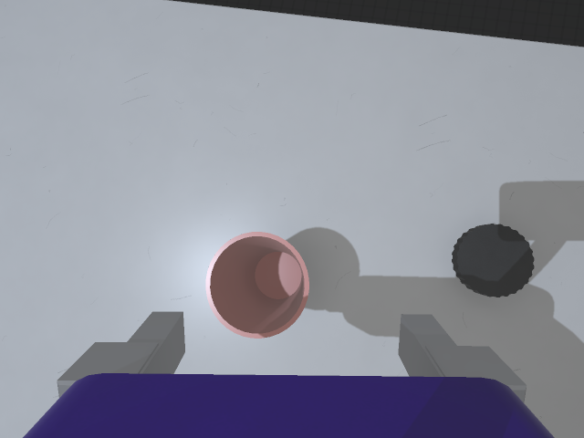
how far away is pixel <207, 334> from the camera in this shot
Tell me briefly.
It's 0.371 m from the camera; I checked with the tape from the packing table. It's 0.371 m away.
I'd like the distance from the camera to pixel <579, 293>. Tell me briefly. 0.334 m from the camera.
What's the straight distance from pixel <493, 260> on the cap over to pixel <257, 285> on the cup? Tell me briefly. Straight line: 0.22 m.
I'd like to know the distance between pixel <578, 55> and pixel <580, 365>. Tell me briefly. It comes to 0.29 m.
